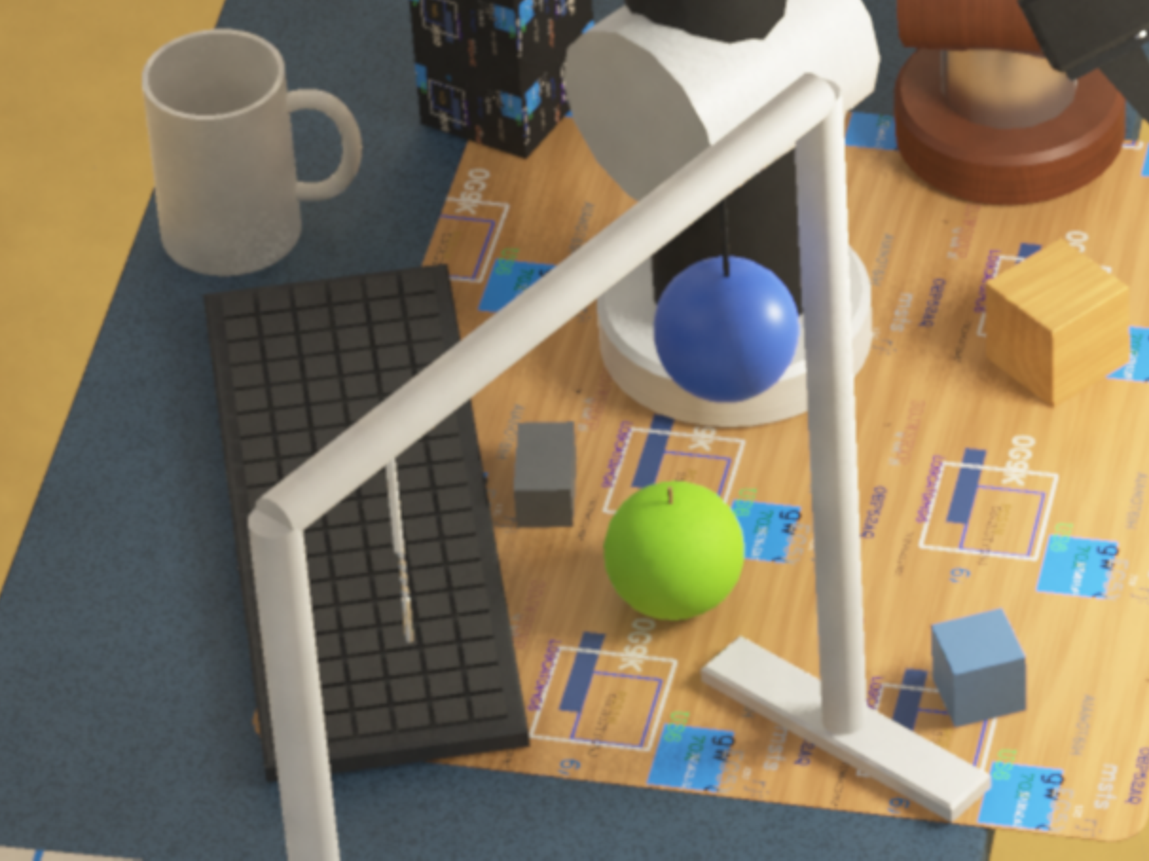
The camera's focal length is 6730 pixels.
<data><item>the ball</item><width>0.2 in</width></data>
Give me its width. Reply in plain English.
About 0.2 ft, going by the photo. Is 0.2 in a typo?
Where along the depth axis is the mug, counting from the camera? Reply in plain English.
Looks like 11.6 ft.
